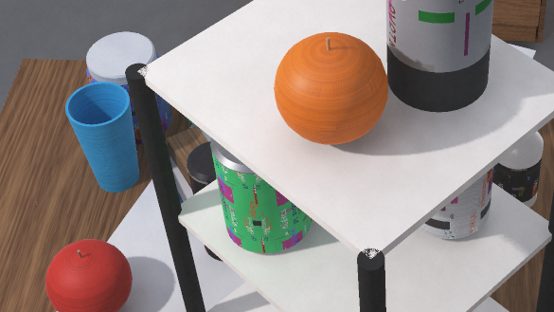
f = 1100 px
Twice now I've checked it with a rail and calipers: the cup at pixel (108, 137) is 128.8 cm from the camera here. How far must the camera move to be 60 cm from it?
68.8 cm

